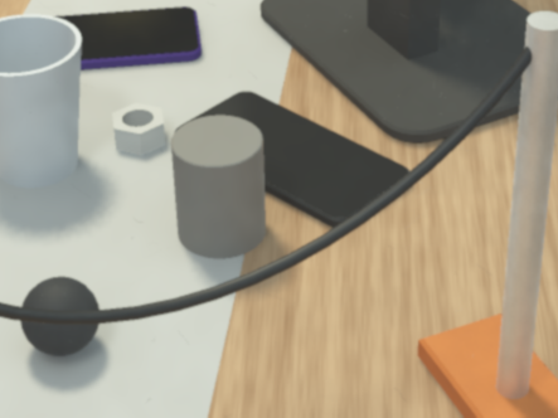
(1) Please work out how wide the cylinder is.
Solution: 5.1 cm, roughly.
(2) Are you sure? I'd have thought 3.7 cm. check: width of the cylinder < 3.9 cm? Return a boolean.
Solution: false
